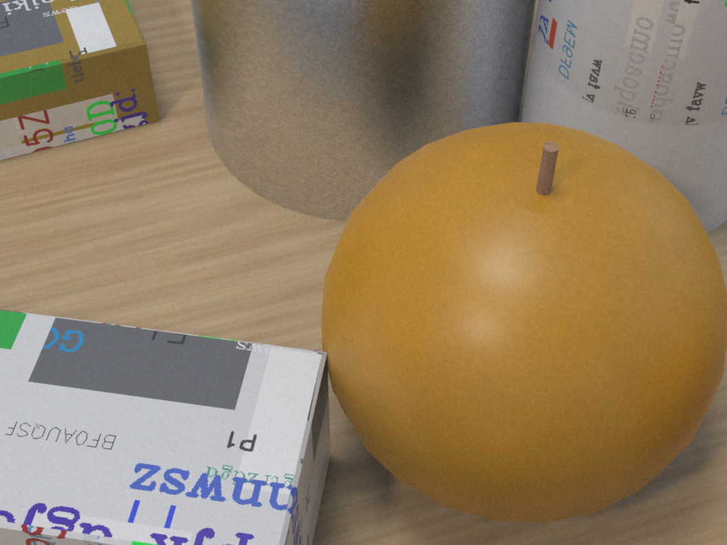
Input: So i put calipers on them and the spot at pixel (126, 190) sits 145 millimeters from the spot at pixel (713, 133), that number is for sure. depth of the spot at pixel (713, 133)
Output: Roughly 253 millimeters
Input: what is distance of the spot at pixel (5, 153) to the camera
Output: Roughly 296 millimeters
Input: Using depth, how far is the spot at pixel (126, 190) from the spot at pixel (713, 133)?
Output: 145 millimeters
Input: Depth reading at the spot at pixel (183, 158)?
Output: Roughly 299 millimeters
